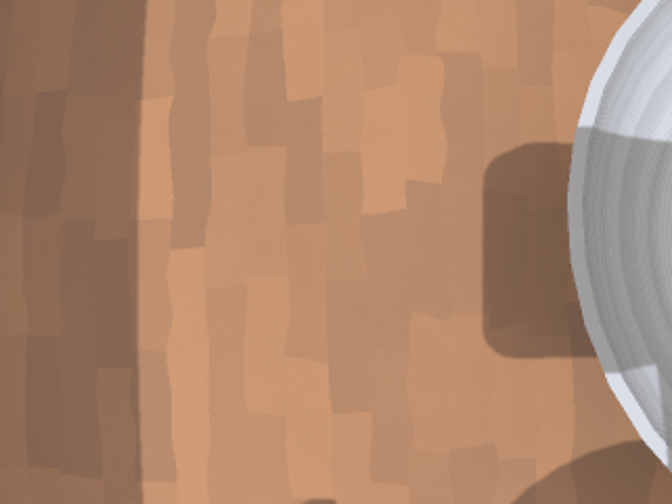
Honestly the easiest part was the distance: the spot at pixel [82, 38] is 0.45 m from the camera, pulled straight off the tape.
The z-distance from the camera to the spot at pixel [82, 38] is 0.45 m.
